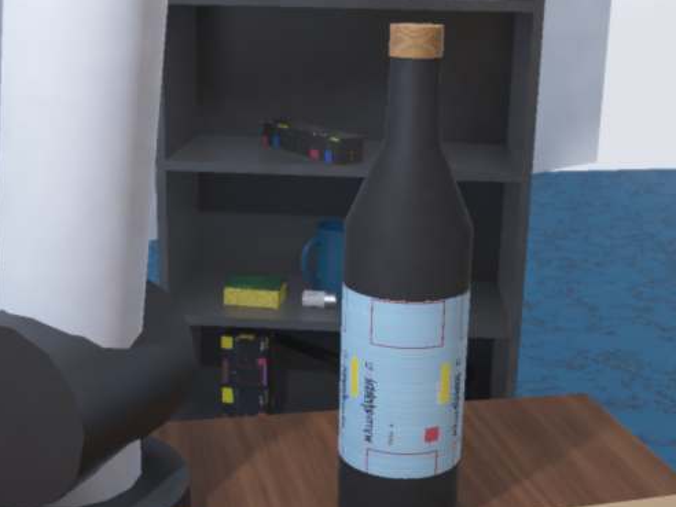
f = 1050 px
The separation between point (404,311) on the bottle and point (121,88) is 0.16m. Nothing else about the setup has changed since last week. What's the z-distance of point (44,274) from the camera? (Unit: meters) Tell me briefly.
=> In camera coordinates, point (44,274) has a depth of 0.442 meters.
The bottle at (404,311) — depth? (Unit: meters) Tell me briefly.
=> The camera is separated from the bottle at (404,311) by 0.48 meters.
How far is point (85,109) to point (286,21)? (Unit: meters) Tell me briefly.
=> As the crow flies, point (85,109) to point (286,21) is 0.972 meters.
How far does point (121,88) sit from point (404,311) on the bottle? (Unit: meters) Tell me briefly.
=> The direct distance between point (404,311) on the bottle and point (121,88) works out to 0.16 meters.
